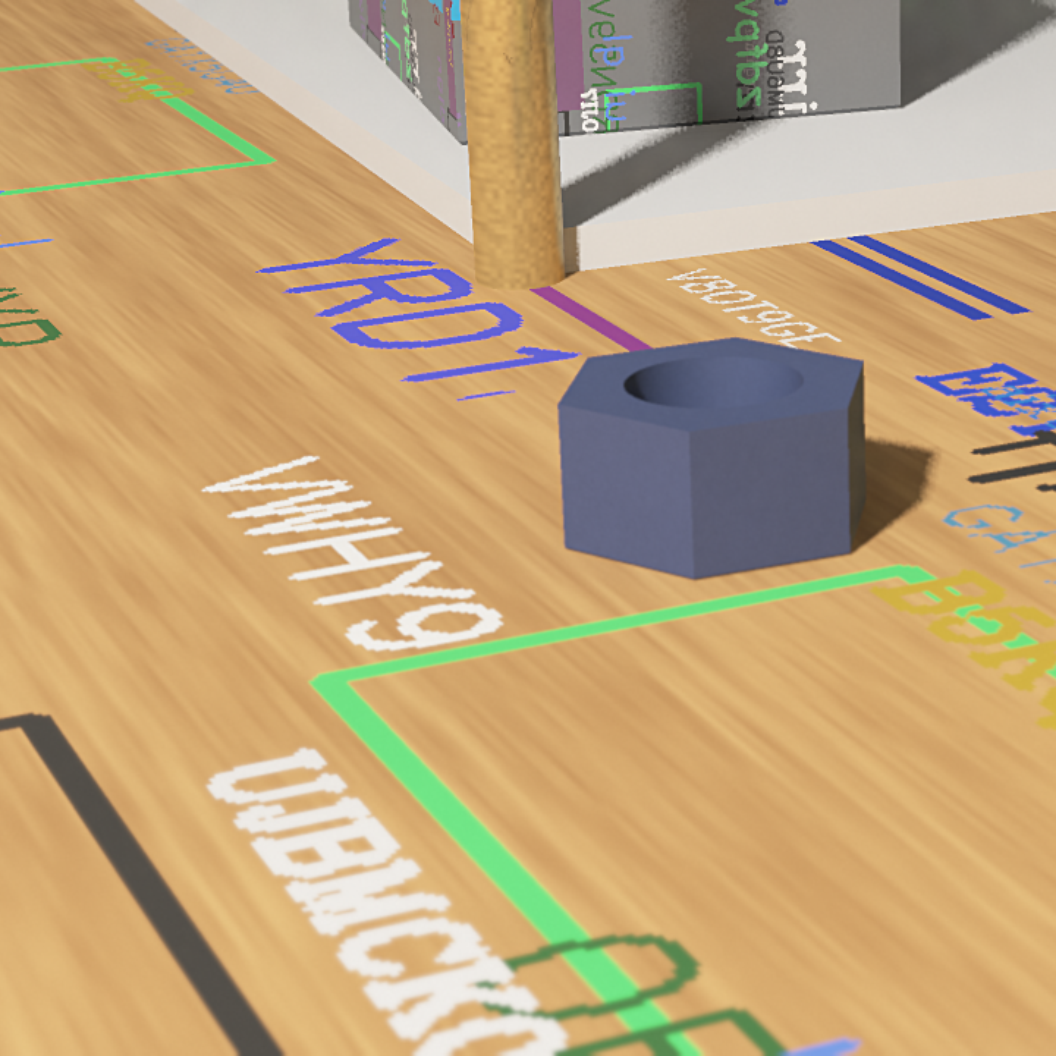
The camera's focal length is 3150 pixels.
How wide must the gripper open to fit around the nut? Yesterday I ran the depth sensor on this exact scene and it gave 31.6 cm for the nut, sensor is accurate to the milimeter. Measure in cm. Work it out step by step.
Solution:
Distance = 31.6 cm (from the question)
Opposite edges: (560, 466), (865, 451)
Span in pixels = sqrt((865 - 560)**2 + (466 - 451)**2) = 305 px
Real span = distance * span in pixels / focal length = 31.6 * 305 / 3150 = 3.1 cm
